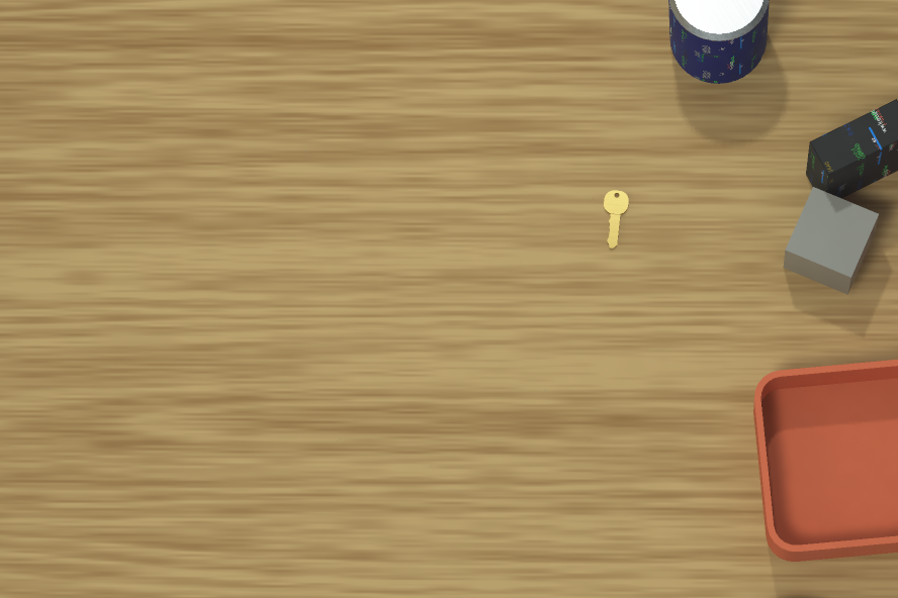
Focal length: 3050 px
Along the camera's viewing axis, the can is 2.22 metres out.
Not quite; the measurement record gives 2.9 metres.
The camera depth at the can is 2.9 metres.
